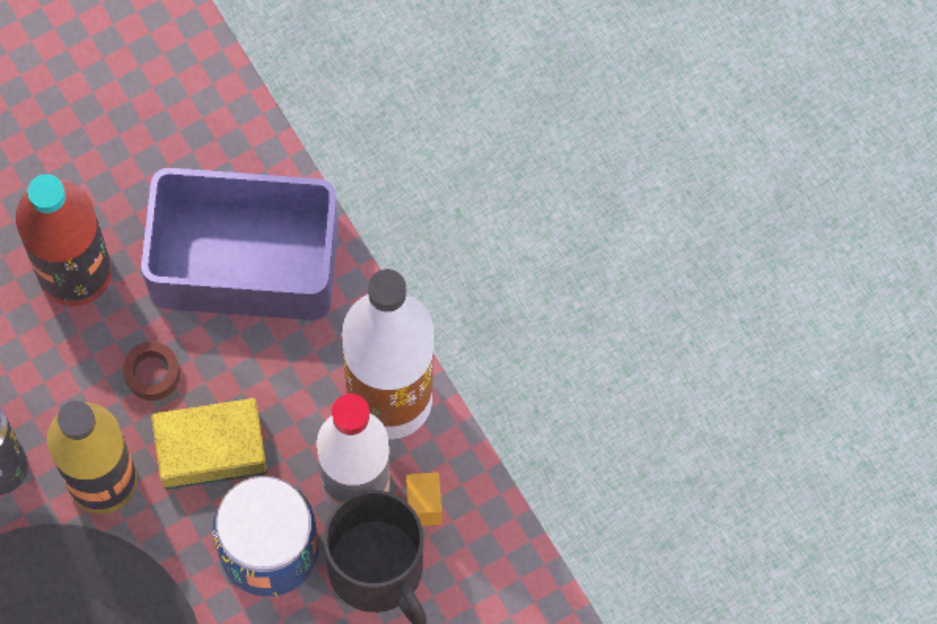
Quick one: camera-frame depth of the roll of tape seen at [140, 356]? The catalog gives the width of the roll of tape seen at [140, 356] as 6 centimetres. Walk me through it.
True span ≈ 6.0 cm (given)
Opposite edges: (127, 379), (176, 363)
Span in the image = √((176 - 127)² + (379 - 363)²) = 52 px
Focal length ≈ 2650 px
Depth = focal length × true span / span in the image = 2650 × 6.0 / 52 = 305.8 cm
